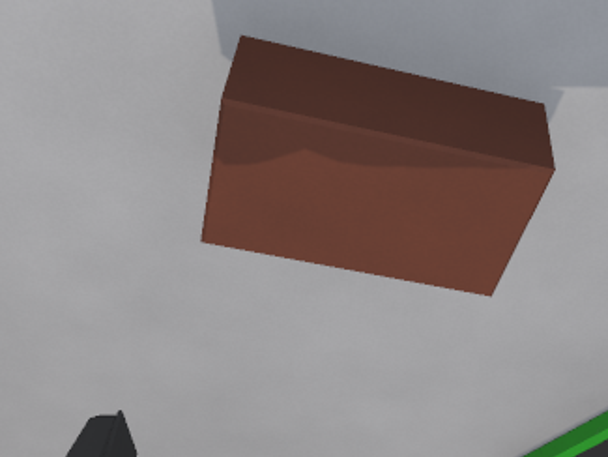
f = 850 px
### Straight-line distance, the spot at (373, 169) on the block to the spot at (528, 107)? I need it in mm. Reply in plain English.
Somewhere around 35 mm.

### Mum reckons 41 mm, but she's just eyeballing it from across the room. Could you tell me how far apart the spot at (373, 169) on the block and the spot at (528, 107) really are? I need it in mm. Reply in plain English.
35 mm

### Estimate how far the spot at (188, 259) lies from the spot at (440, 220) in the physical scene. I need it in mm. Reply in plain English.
~73 mm

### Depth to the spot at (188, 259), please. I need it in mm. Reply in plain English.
Roughly 210 mm.

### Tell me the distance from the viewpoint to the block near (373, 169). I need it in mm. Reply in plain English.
Somewhere near 155 mm.

